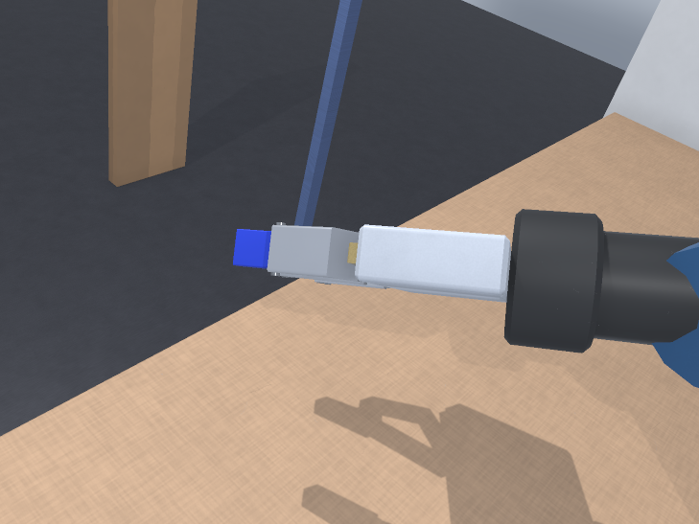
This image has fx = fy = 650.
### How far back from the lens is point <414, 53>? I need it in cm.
372.2

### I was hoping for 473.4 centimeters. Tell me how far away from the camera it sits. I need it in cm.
372.2

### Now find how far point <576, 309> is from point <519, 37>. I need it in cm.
452.7

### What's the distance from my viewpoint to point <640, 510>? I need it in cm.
40.6

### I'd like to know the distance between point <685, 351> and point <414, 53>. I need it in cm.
364.2

